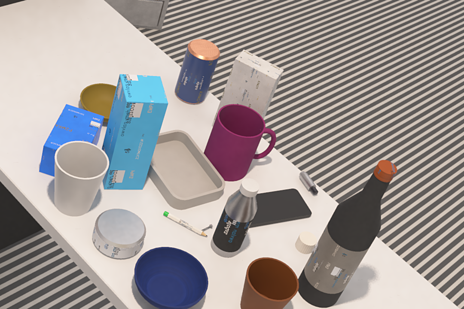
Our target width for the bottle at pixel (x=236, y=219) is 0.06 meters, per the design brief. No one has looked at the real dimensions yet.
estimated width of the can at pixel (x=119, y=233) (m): 0.08
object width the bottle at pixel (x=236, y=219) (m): 0.05
